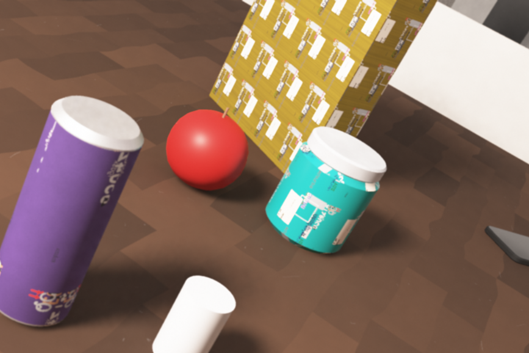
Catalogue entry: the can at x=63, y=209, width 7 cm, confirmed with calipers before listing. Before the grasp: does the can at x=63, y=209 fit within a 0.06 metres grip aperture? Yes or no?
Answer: No.
